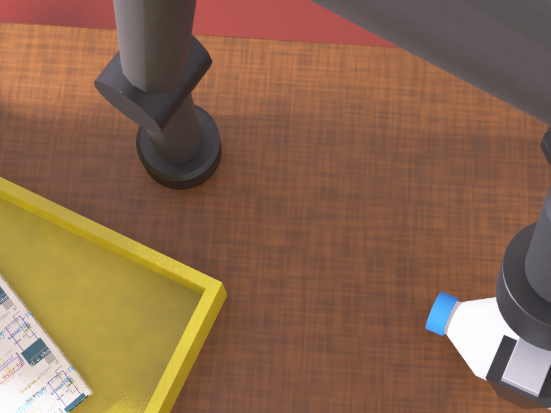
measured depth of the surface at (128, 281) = 61.7 centimeters
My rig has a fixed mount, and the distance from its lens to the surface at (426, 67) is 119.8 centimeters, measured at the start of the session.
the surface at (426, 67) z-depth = 119.8 centimeters
